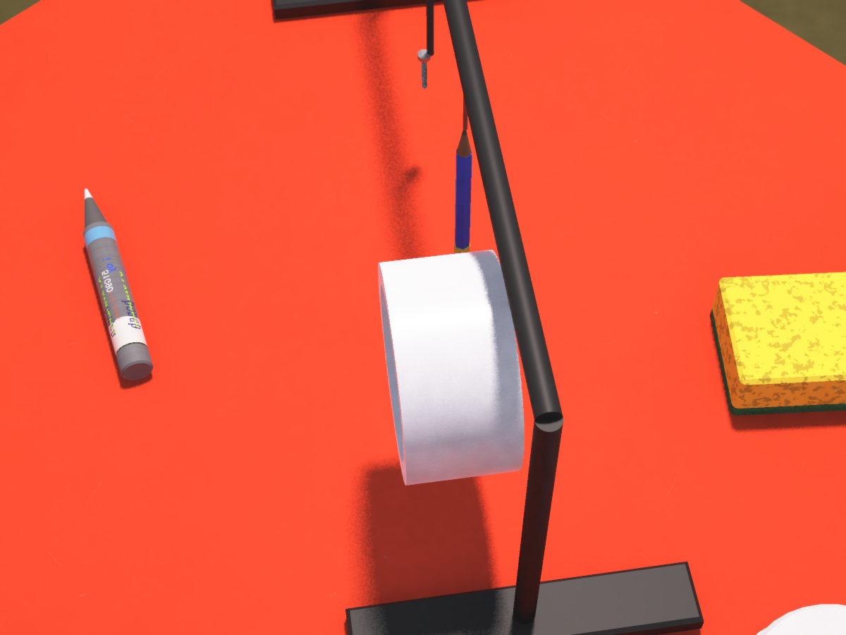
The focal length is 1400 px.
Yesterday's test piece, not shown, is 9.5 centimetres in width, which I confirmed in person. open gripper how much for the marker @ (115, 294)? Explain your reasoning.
Distance from the camera ≈ 73.5 cm
Opposite edges: (97, 288), (127, 279)
Size in the image = √((127 − 97)² + (288 − 279)²) = 31 px
Real size = distance from the camera × size in the image / focal length = 73.5 × 31 / 1400 = 1.6 cm
